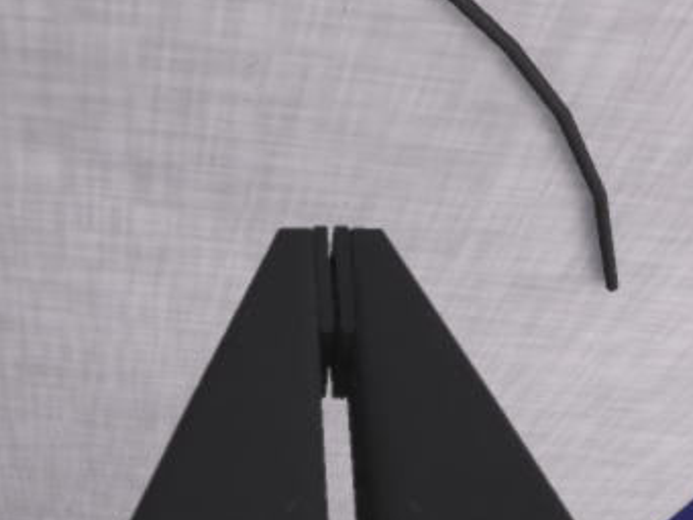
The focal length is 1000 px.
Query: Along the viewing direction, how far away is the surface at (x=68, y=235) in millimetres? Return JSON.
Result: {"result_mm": 331}
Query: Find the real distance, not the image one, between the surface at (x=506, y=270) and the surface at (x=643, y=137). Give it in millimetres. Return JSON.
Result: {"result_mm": 73}
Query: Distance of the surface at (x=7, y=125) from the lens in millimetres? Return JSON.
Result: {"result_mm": 285}
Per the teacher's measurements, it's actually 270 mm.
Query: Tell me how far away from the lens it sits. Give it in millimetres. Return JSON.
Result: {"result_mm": 270}
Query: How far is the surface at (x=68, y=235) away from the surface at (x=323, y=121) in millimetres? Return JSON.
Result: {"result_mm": 97}
